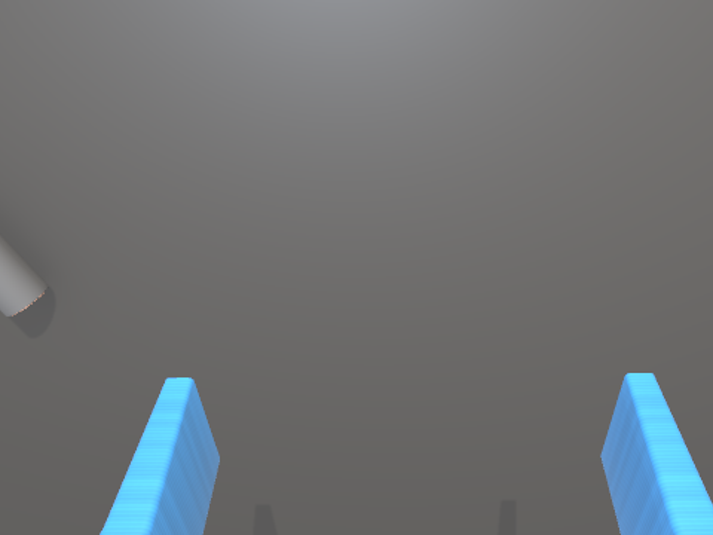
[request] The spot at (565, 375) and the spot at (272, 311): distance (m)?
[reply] Roughly 0.092 meters in a straight line.
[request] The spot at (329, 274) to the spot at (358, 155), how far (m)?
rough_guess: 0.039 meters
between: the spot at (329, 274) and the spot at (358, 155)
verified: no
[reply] Roughly 0.038 meters.
